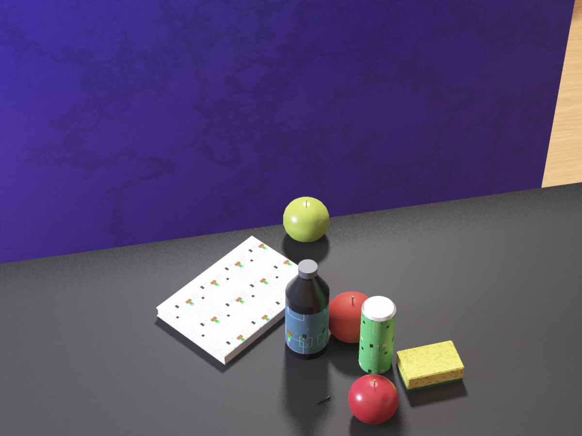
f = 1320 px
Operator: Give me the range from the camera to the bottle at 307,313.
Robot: 2.04 m.
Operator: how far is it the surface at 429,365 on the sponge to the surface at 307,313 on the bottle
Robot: 0.21 m.
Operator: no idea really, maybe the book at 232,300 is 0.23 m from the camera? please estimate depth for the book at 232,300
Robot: 2.19 m.
